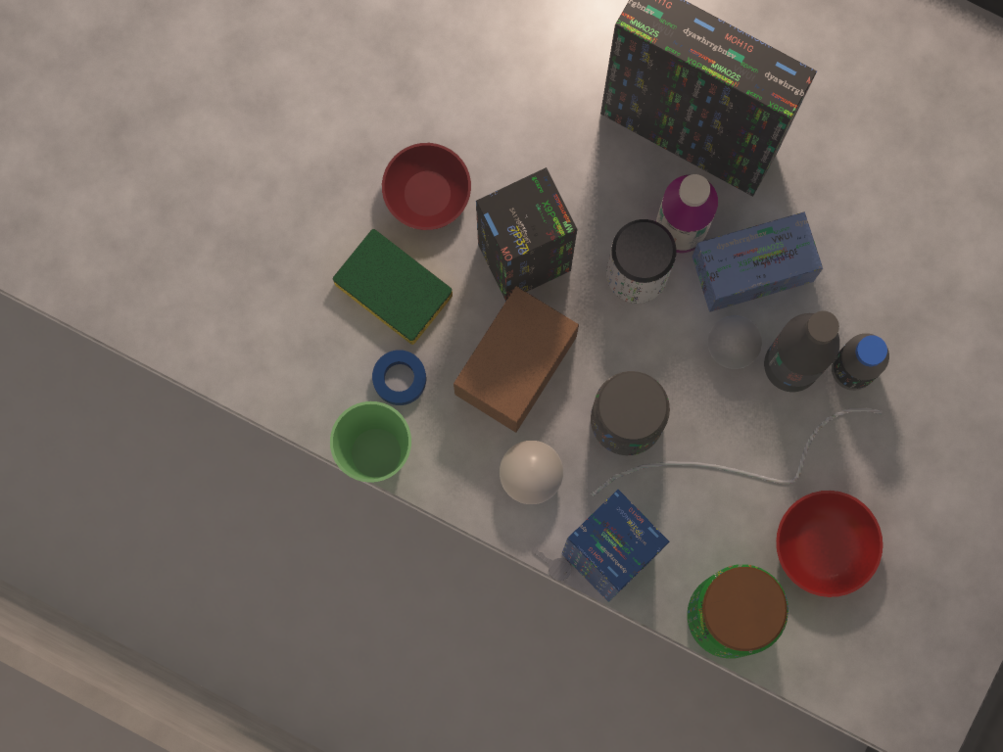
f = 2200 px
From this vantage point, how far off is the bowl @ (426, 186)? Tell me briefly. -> The depth is 2.36 m.
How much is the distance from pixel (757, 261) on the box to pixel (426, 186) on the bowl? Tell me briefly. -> Around 0.37 m.
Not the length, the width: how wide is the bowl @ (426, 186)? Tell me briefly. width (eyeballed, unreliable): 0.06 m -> 0.09 m, roughly.
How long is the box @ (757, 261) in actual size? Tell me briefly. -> About 0.12 m.
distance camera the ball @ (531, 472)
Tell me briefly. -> I'd estimate 2.25 m.
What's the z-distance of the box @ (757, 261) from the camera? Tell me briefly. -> I'd estimate 2.28 m.
